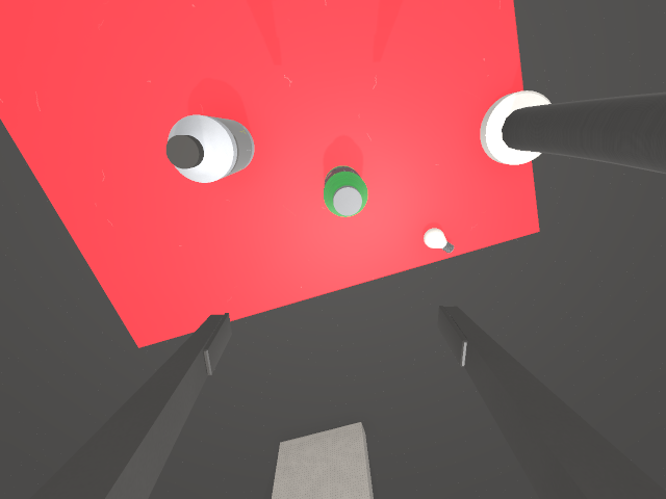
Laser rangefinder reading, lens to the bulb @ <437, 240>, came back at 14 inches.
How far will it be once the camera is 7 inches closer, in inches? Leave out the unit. 7
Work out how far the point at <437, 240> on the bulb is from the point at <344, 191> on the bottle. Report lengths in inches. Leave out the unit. 6
